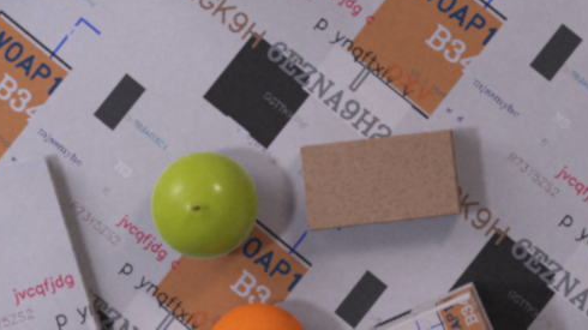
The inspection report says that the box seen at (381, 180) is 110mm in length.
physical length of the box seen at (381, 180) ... 110mm.
